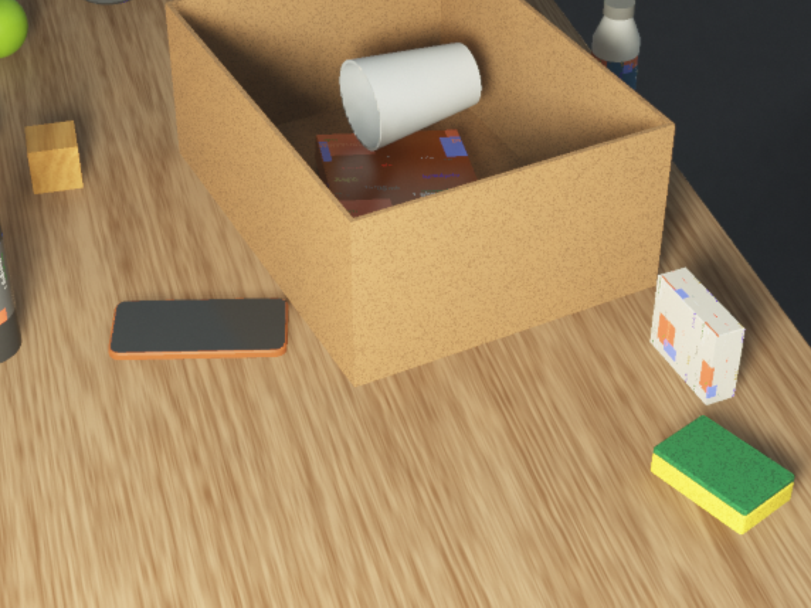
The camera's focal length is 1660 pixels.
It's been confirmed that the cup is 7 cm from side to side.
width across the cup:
7 cm.
